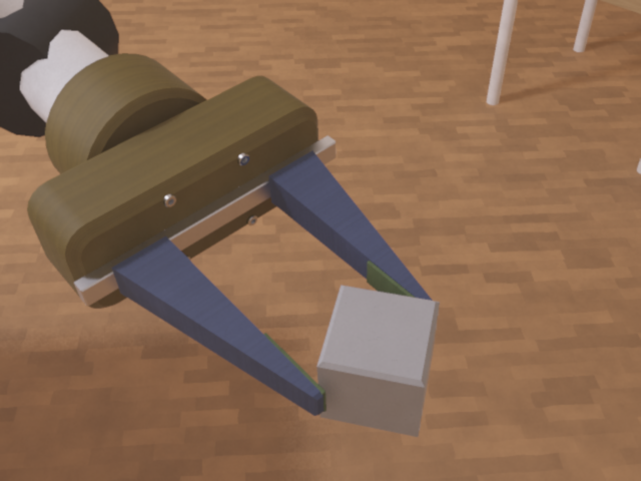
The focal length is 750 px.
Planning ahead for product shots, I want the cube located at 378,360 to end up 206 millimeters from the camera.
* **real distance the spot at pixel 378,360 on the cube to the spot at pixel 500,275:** 1123 millimeters
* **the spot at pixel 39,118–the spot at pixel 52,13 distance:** 50 millimeters
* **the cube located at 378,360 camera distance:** 227 millimeters
